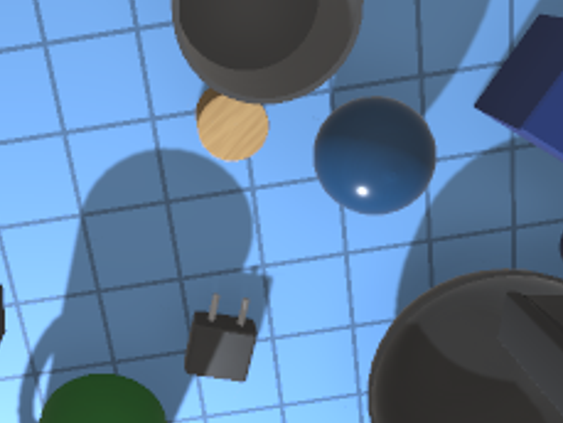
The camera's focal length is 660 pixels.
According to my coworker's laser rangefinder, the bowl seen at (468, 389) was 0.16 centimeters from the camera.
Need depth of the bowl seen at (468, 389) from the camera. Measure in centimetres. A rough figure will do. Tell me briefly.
I think there's been a mix-up: it looks like 49 centimeters, not 0.16 centimeters.
